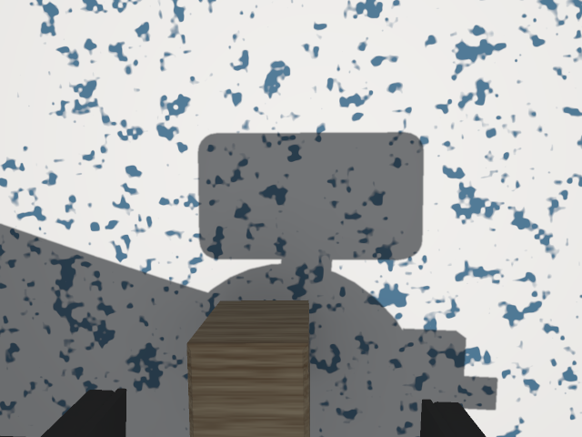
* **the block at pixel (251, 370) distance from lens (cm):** 11.3
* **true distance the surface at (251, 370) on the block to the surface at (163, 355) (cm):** 6
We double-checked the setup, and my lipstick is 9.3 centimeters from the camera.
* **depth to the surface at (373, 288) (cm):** 15.6
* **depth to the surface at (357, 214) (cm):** 15.5
